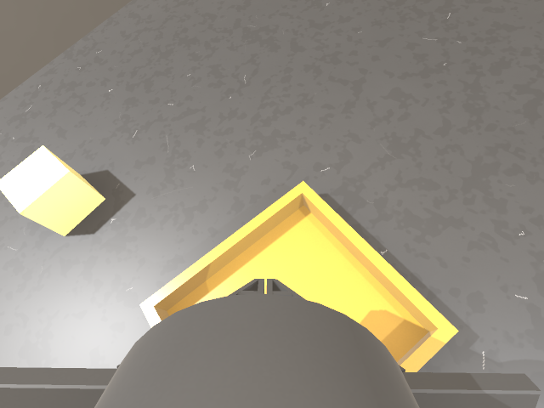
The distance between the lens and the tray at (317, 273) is 19 cm.
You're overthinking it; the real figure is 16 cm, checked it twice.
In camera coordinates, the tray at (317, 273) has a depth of 16 cm.
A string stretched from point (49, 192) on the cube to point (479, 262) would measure 23 cm.
